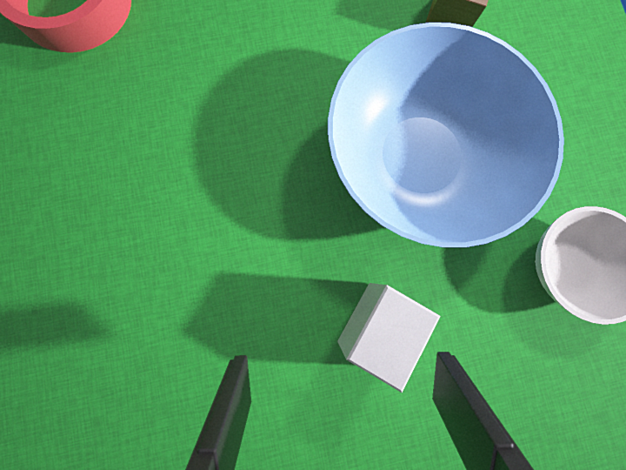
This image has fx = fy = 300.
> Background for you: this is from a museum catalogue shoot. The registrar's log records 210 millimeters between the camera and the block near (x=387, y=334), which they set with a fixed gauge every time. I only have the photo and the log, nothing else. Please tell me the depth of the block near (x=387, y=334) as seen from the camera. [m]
0.21
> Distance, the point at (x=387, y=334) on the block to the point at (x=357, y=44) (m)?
0.284
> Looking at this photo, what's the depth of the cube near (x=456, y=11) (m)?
0.283
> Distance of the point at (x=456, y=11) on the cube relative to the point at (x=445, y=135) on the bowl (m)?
0.114
